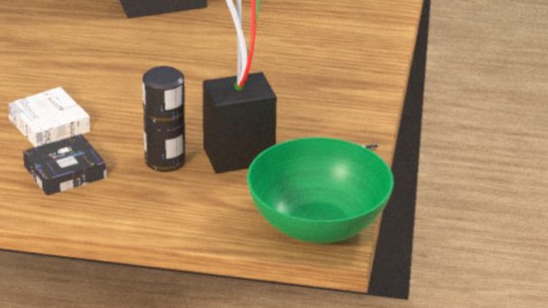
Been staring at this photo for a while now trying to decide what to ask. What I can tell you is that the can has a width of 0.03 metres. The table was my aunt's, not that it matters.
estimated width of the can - 0.03 metres
